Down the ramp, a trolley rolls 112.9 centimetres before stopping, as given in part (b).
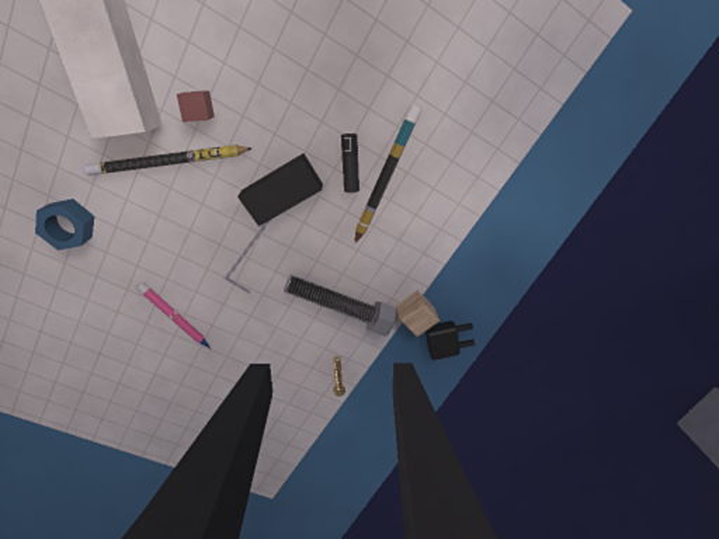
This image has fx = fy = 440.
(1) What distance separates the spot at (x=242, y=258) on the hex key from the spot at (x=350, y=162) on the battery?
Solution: about 14.3 centimetres
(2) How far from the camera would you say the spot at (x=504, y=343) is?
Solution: about 153.1 centimetres
